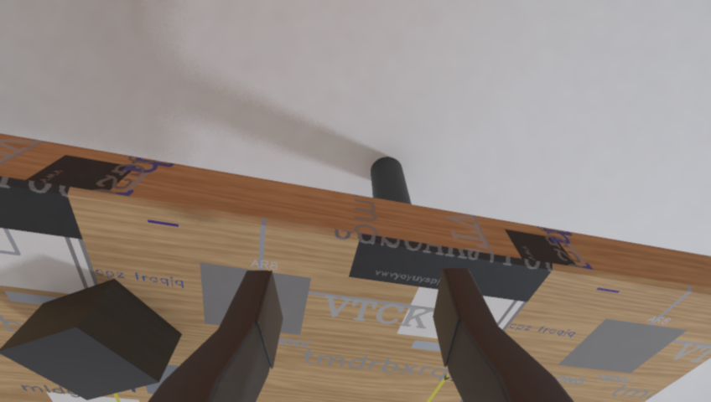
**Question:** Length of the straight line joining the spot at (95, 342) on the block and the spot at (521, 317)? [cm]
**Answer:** ~18 cm

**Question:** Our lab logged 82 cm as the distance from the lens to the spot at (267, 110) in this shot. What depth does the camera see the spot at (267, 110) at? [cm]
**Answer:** 82 cm

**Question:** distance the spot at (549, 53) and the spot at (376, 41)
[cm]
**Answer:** ~40 cm

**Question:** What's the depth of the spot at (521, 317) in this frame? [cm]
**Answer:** ~15 cm

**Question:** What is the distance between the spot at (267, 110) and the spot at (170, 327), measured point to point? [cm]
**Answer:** ~74 cm

